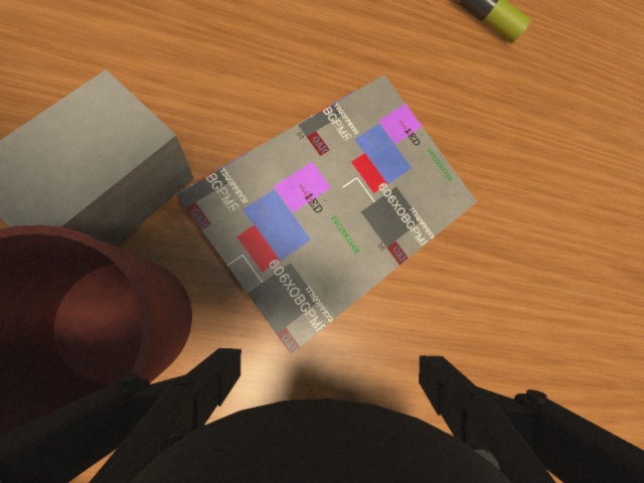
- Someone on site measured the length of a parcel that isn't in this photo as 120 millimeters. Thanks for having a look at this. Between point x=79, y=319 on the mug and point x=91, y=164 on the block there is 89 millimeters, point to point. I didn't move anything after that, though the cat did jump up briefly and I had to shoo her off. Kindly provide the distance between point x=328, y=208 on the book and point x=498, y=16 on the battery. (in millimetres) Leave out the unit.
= 230
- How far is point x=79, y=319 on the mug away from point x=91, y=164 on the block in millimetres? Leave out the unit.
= 89
